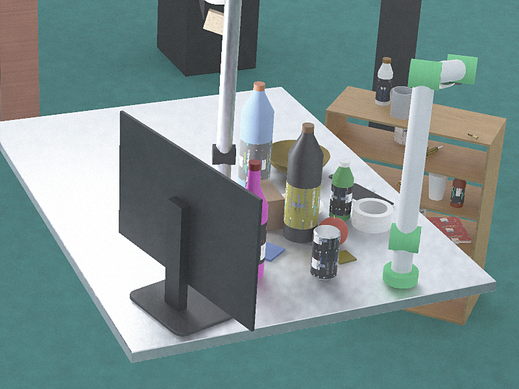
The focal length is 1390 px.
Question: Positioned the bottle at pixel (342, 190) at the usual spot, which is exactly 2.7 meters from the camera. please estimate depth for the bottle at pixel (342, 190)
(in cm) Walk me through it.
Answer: Distance ~ 270.0 cm, as given
There's nothing to calculate: the depth is 270.0 cm.
